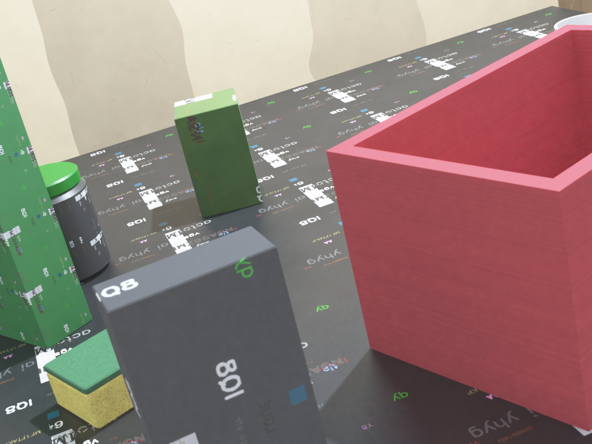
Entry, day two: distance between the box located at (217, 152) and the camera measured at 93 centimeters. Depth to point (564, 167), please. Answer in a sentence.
It's 75.9 centimeters away.

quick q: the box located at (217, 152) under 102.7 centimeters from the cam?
Yep

